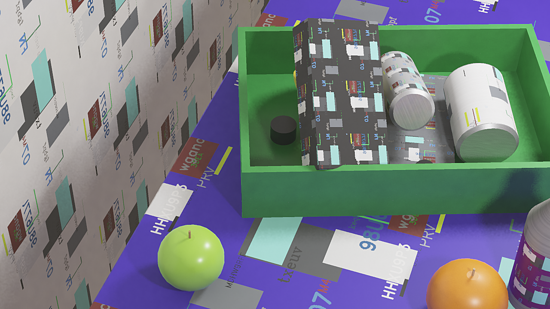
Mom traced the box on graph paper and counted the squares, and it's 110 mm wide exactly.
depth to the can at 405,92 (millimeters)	1326
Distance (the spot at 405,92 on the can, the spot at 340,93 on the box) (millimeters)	86
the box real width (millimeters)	110
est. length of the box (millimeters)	185
